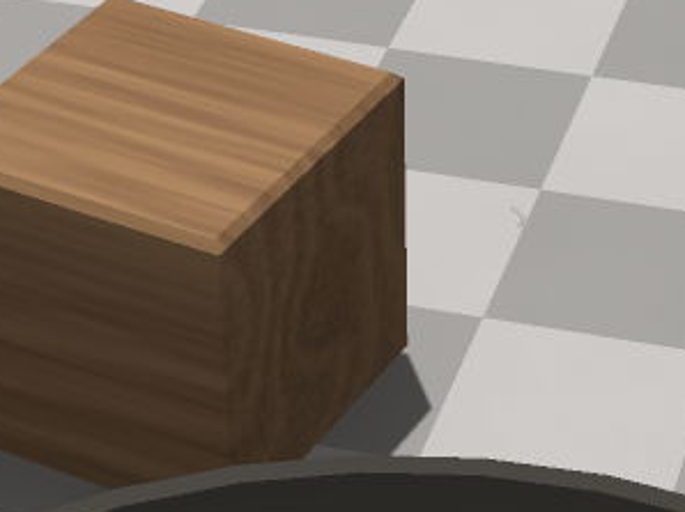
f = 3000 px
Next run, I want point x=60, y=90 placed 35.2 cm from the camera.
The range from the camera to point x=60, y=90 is 37.3 cm.
